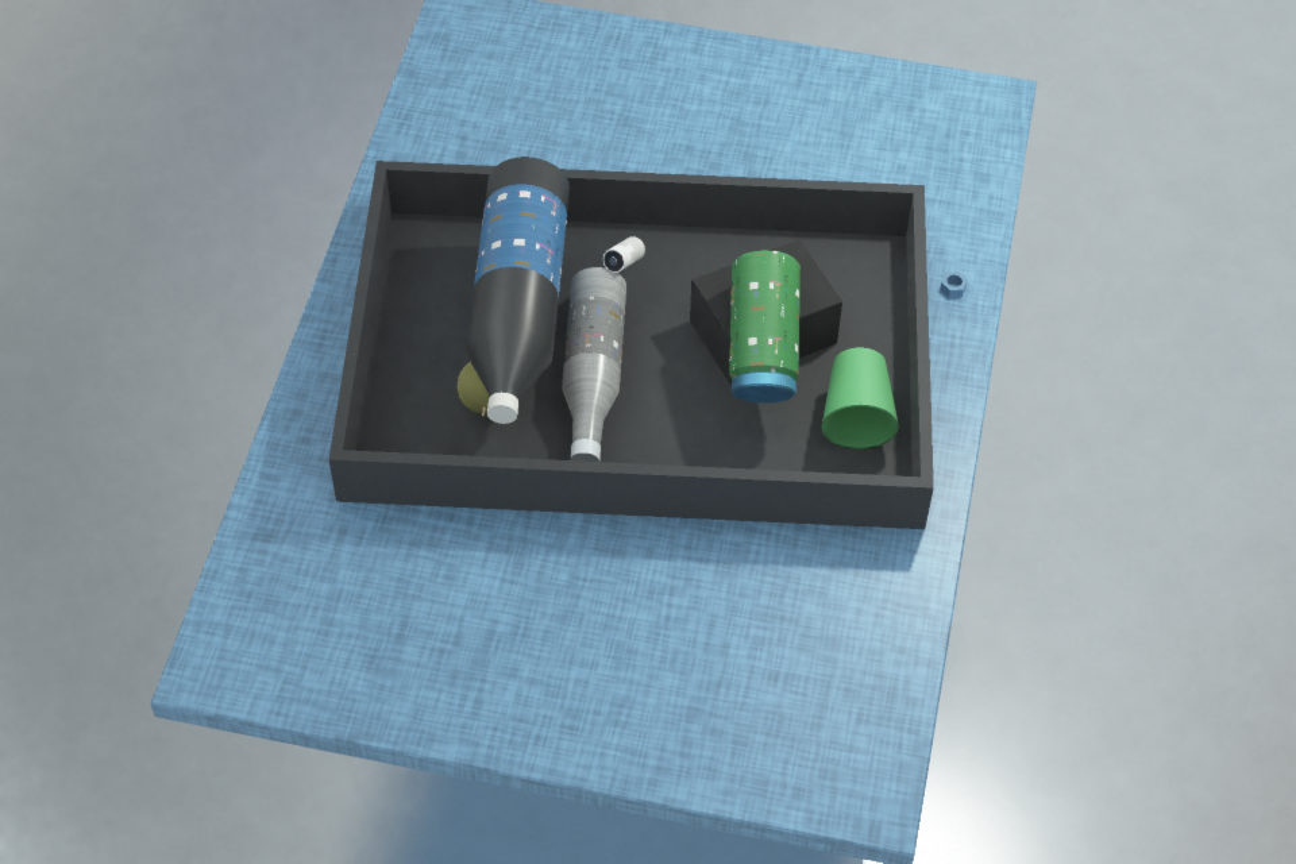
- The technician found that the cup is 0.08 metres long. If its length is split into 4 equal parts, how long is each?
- That comes to 0.02 metres.
